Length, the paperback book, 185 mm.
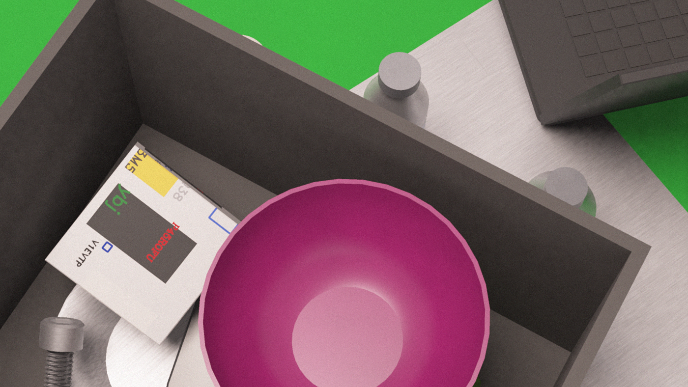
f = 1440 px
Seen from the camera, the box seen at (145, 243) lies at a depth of 1014 mm.
